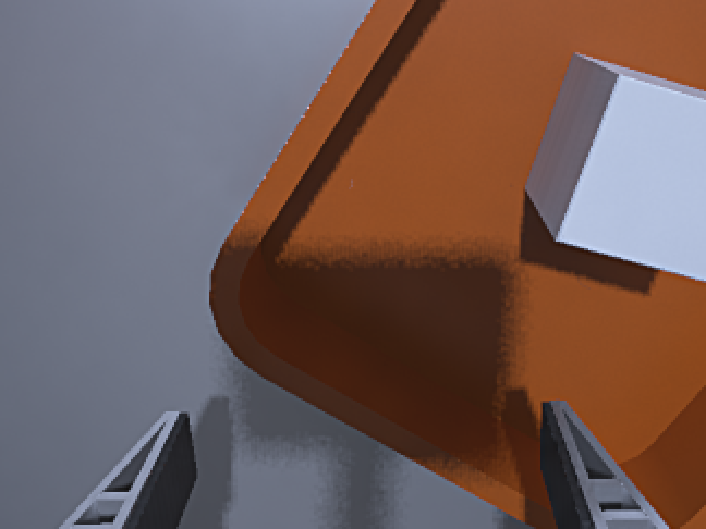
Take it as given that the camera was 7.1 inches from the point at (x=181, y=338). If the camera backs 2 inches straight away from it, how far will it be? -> 9.1 inches
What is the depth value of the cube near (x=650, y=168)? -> about 4.7 inches
